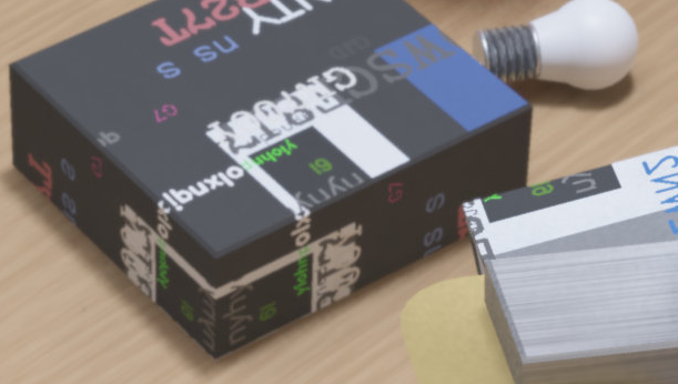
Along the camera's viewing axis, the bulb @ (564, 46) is 80 cm out.
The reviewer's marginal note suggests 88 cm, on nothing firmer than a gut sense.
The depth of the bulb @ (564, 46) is 80 cm.
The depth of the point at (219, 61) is 78 cm.
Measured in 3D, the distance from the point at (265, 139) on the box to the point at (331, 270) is 3 cm.
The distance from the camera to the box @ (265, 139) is 76 cm.
